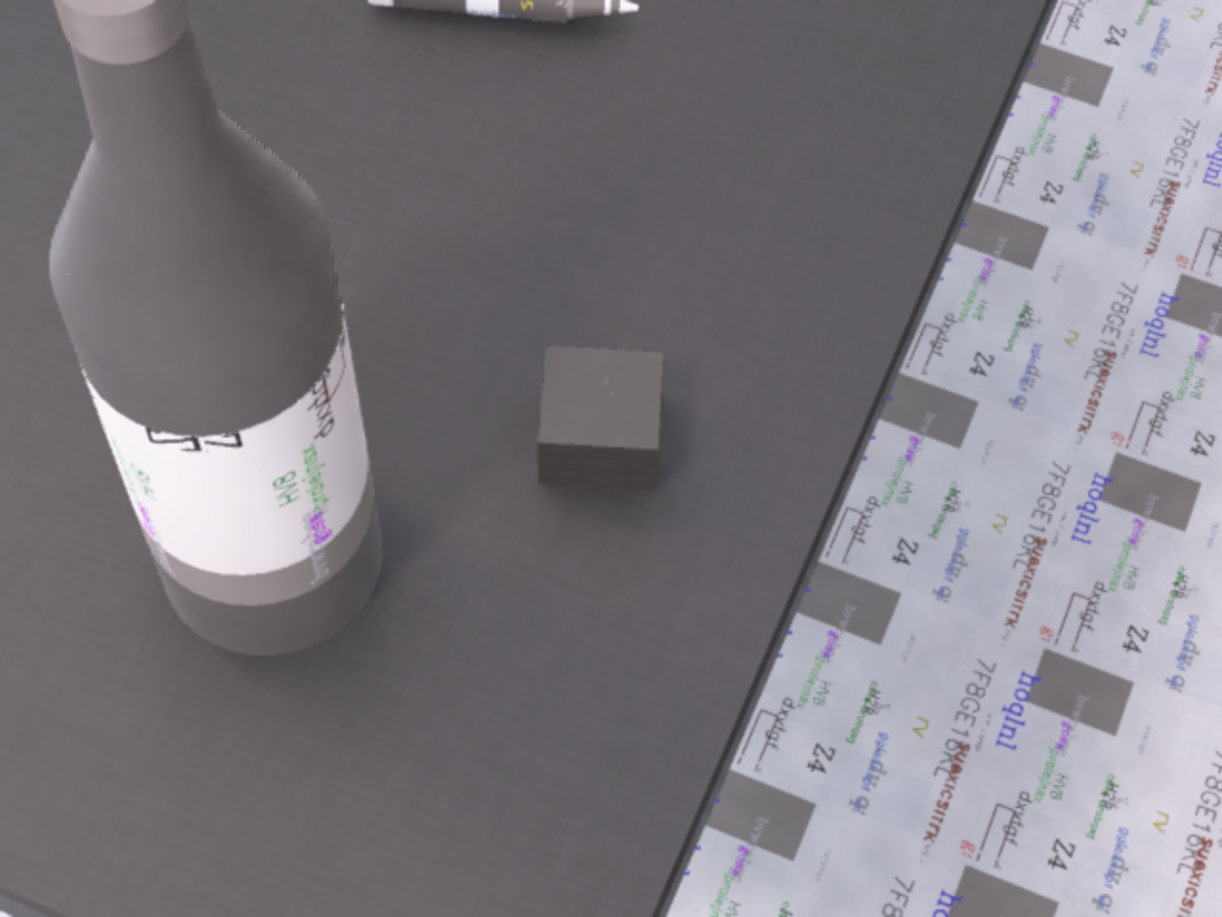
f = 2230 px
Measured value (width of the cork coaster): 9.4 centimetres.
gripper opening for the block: 4 centimetres
